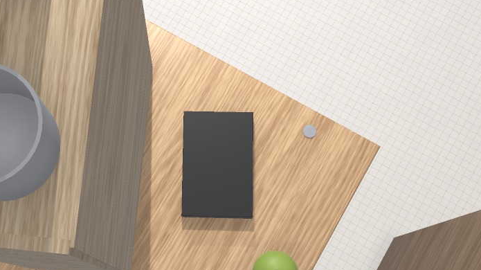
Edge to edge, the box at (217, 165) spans 0.11m.
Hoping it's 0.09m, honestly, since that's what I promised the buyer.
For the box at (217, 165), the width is 0.11m.
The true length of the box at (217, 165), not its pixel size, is 0.17m.
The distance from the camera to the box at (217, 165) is 1.25m.
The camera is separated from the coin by 1.27m.
